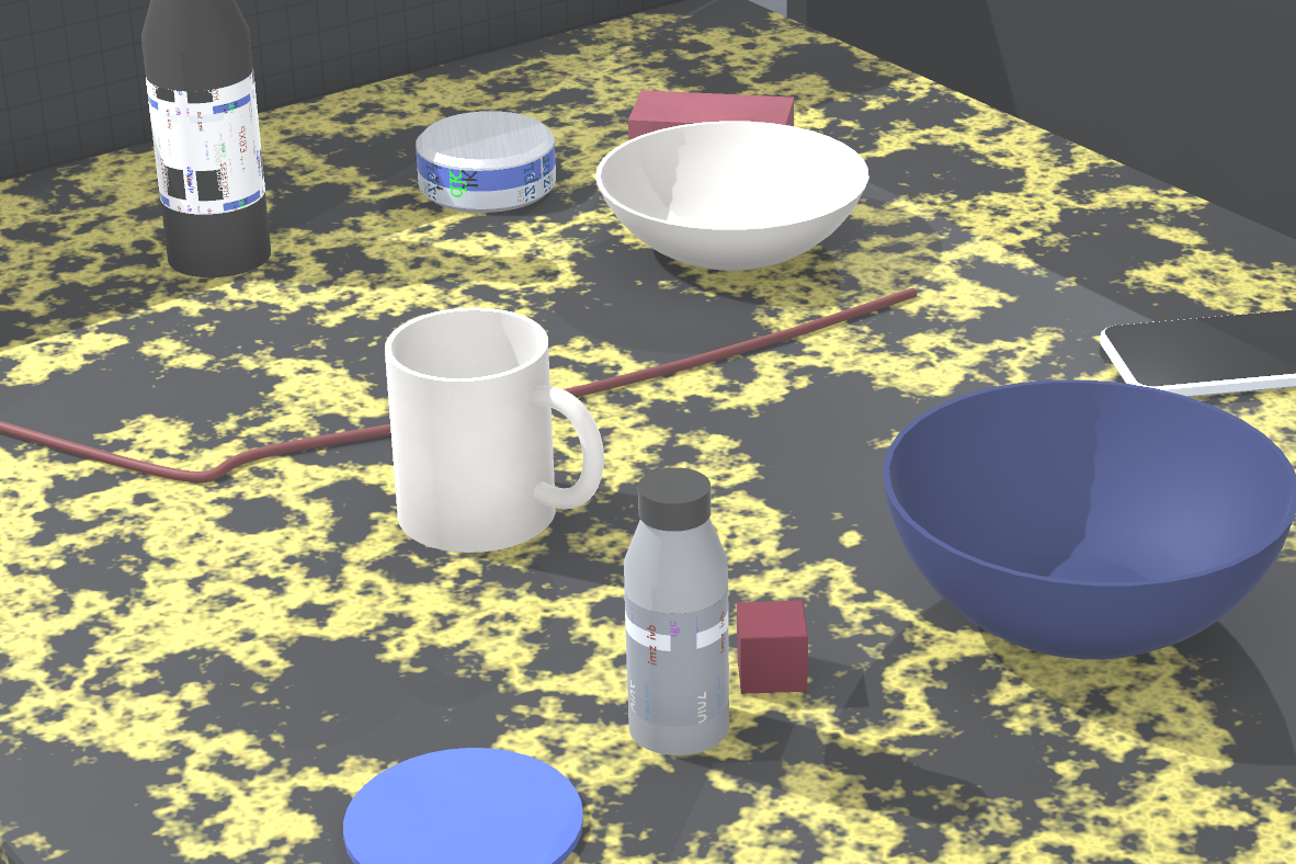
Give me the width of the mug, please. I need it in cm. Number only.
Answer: 9.9
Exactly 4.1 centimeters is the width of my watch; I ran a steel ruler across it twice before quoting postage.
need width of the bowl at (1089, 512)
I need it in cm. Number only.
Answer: 18.2
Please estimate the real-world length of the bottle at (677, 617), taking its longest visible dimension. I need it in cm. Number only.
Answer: 12.6
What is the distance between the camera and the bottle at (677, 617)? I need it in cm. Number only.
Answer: 111.2
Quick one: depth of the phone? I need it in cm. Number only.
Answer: 145.8
